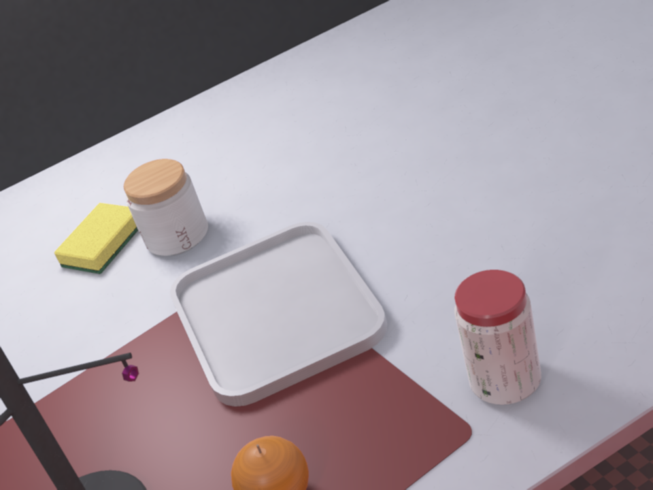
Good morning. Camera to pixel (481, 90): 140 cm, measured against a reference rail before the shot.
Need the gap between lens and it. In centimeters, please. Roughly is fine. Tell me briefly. The camera sees pixel (481, 90) at a depth of 140 cm.
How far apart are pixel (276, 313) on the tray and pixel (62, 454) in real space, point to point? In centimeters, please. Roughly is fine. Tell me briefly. Going straight from pixel (276, 313) on the tray to pixel (62, 454) covers 31 cm.
